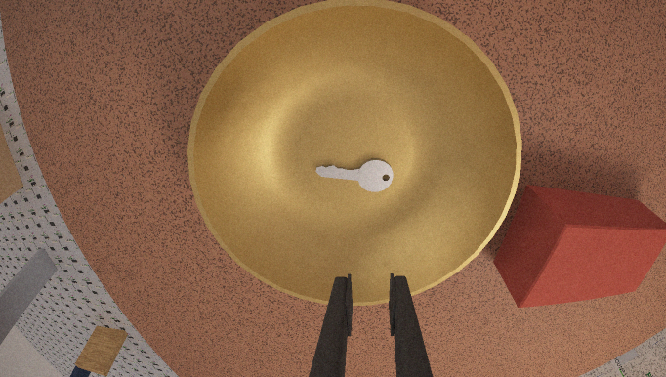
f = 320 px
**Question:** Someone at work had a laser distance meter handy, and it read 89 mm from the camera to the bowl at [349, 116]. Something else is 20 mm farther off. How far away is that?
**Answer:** That would be 109 mm.

